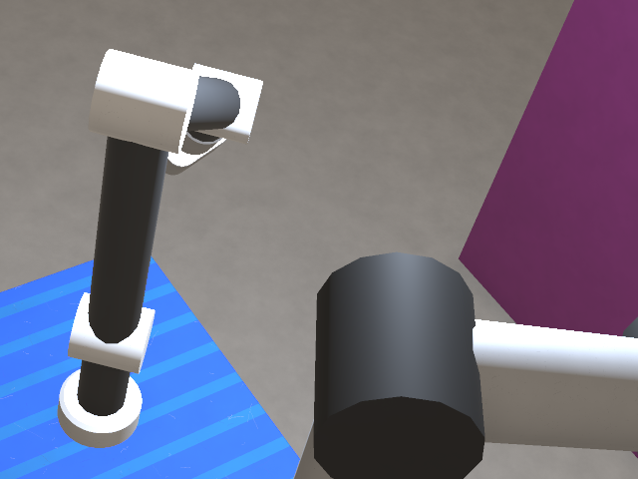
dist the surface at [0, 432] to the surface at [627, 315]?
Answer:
1.332 m
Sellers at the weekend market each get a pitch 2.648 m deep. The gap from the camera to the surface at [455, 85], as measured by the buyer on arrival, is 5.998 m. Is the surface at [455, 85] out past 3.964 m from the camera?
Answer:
yes
